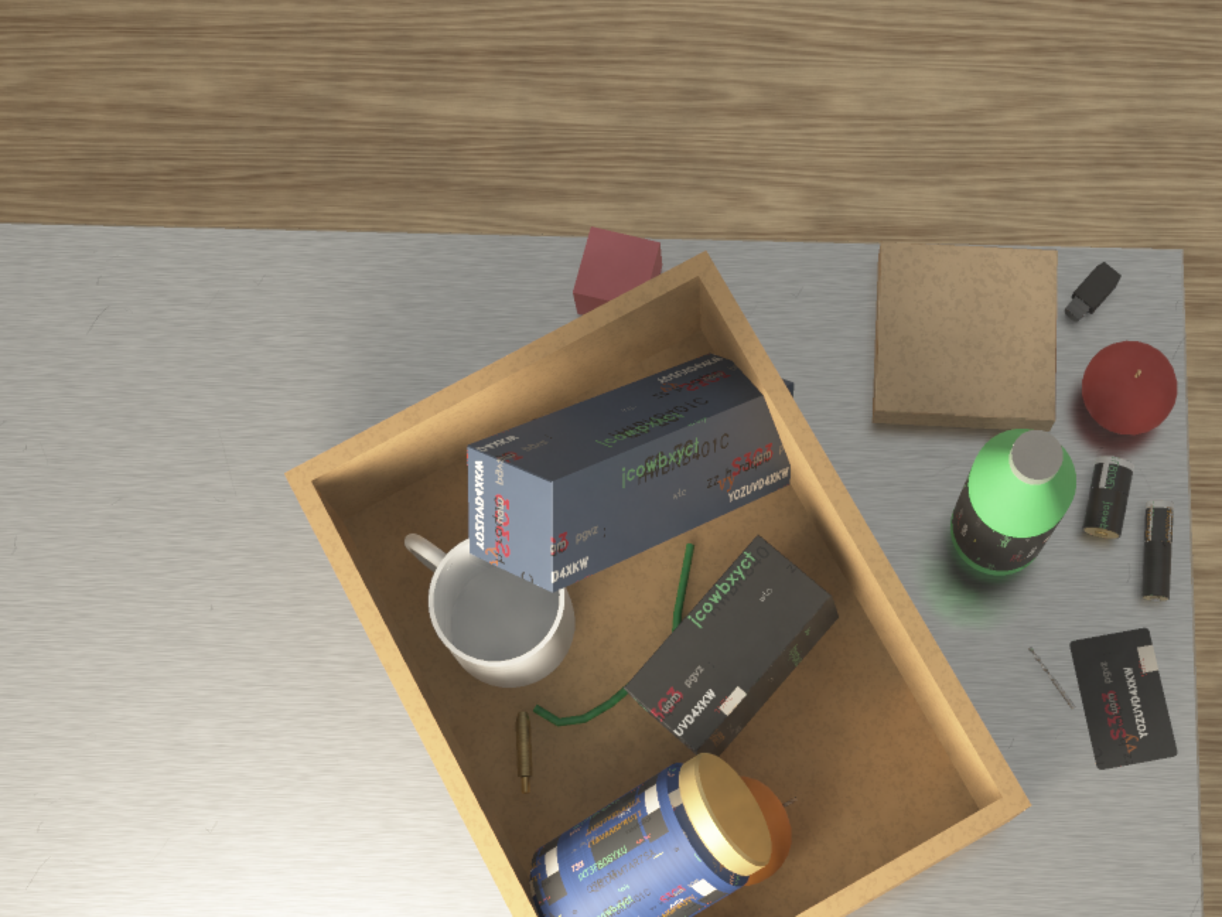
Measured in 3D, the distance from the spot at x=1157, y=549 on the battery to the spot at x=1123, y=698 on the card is 0.3 feet.
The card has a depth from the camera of 4.8 feet.
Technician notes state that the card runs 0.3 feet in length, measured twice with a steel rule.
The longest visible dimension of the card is 0.3 feet.
